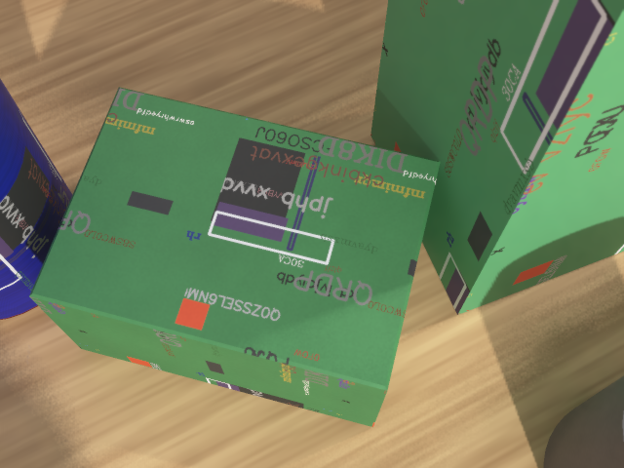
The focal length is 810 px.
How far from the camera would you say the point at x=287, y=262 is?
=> 20.1 centimeters.
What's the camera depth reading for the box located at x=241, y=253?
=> 20.2 centimeters.
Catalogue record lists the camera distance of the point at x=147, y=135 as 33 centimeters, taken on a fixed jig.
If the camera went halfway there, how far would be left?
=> 16.5 centimeters.
